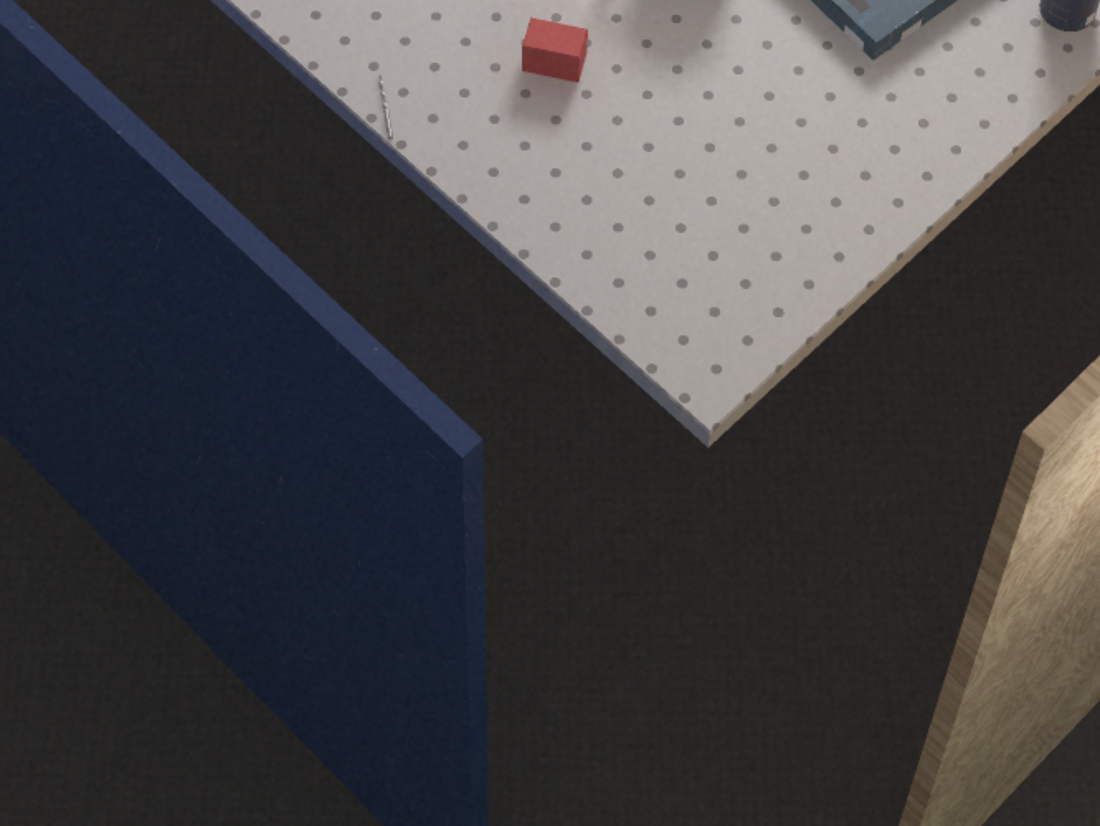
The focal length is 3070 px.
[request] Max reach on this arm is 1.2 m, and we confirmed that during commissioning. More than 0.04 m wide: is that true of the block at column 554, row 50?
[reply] Yep
